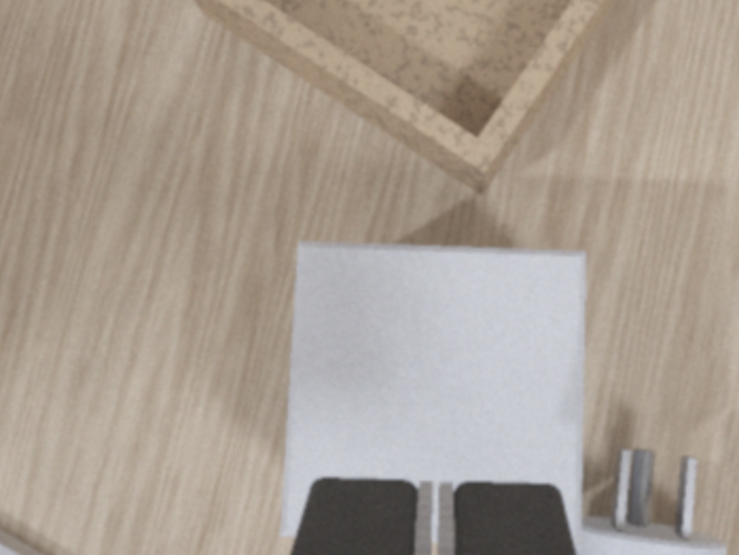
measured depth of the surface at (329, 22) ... 207 millimeters
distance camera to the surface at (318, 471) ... 147 millimeters
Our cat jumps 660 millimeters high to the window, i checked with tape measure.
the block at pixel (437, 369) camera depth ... 148 millimeters
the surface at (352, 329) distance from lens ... 150 millimeters
